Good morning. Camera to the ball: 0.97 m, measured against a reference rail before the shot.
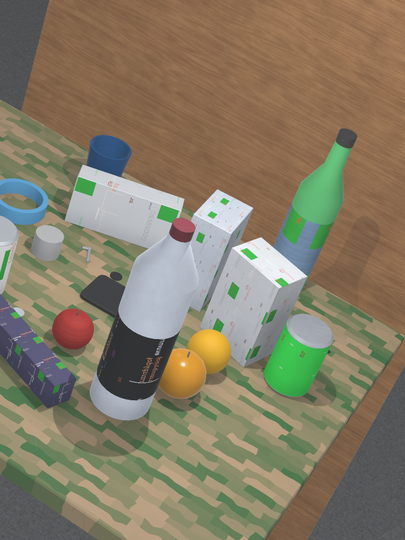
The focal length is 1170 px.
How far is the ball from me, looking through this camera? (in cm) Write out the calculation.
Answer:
Distance from the camera = 97.0 cm (given)
There's nothing to calculate: the depth is 97.0 cm.
